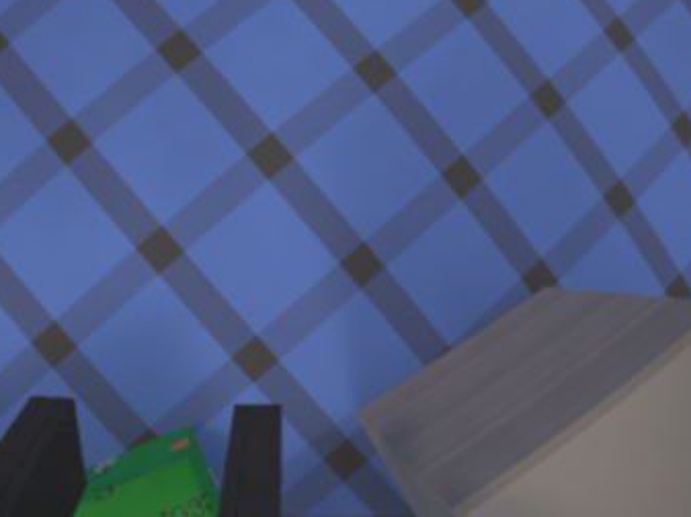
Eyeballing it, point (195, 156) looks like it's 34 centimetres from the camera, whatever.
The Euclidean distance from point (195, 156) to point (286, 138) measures 1.8 centimetres.
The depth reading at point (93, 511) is 9.9 centimetres.
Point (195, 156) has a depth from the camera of 12.7 centimetres.
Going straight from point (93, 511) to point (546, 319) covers 8.6 centimetres.
